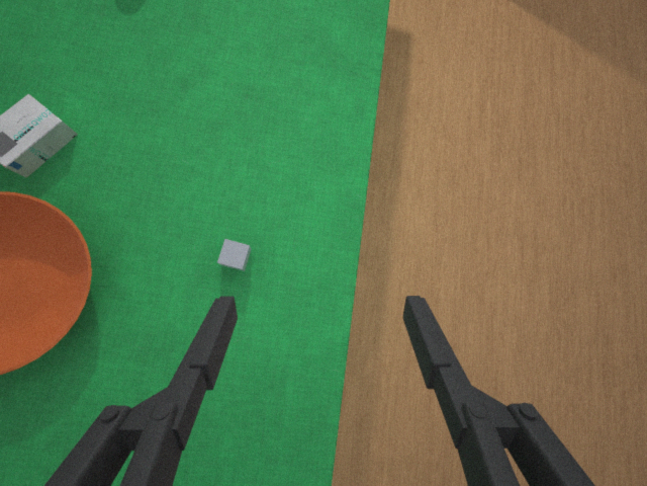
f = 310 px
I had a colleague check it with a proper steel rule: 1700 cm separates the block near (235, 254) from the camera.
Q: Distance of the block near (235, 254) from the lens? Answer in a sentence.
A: Roughly 35.2 cm. The 1700 cm figure must have the wrong number or unit.
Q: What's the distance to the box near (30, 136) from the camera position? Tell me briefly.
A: Looks like 33.7 cm.
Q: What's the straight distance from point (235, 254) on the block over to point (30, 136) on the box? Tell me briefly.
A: Around 25.6 cm, point to point.
